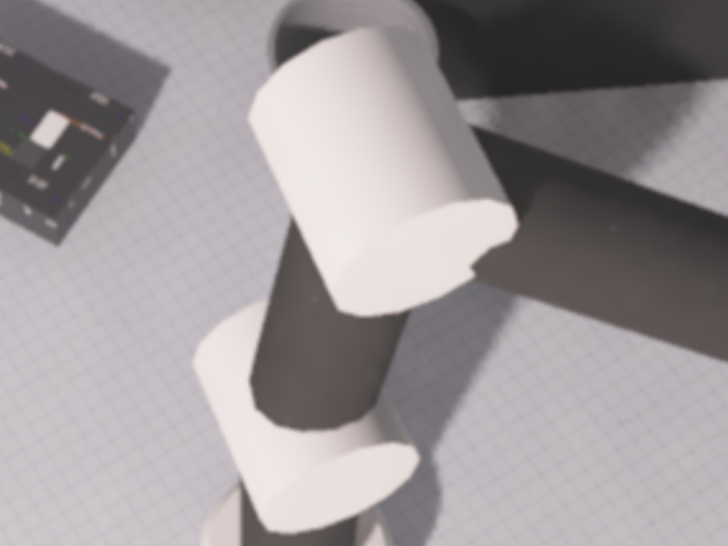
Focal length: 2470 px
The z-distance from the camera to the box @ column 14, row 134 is 110.2 cm.
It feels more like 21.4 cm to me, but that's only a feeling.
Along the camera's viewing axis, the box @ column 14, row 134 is 110.2 cm out.
